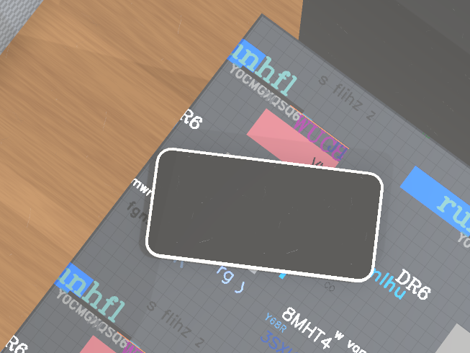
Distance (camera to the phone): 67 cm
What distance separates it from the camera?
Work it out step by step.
Depth ~ 67.0 cm, as given
There's nothing to calculate: the depth is 67.0 cm.
